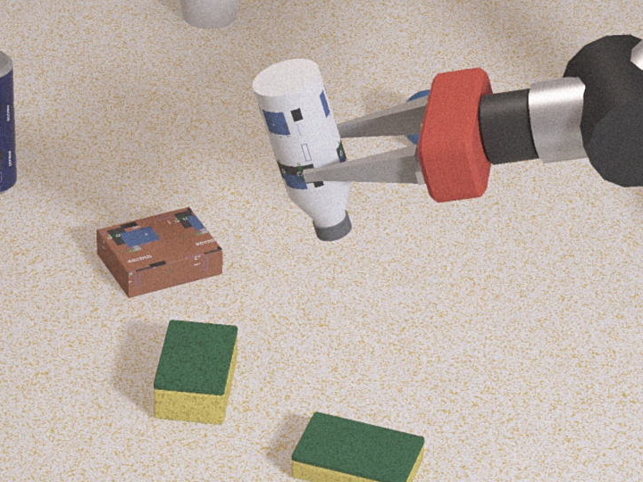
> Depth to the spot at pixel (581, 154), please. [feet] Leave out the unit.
6.8
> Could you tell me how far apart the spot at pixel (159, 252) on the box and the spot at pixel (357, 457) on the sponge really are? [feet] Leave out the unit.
1.1
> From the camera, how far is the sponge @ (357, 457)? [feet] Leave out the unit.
7
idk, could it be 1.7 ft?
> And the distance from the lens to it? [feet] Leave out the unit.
7
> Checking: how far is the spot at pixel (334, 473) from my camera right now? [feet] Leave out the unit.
7
